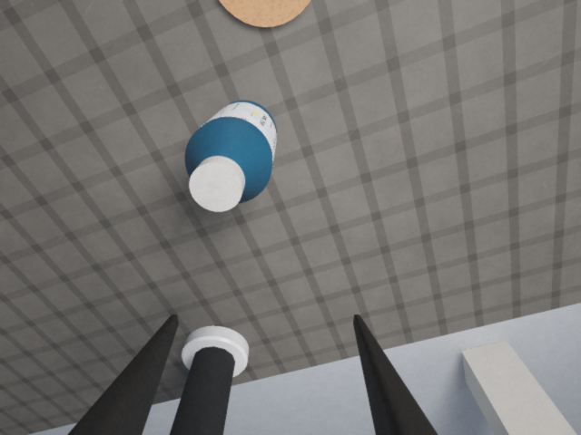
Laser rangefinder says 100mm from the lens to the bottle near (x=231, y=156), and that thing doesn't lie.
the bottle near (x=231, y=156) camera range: 100mm
